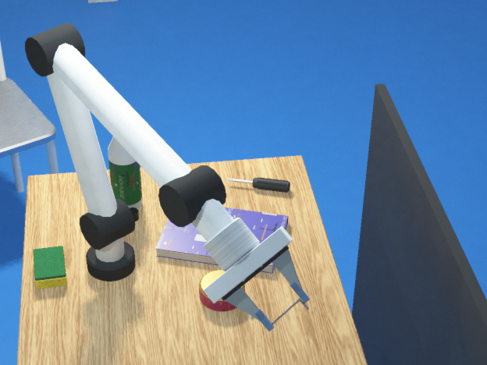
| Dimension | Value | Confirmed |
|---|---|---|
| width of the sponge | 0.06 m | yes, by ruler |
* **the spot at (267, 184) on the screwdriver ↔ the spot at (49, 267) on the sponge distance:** 0.53 m
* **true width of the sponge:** 0.06 m
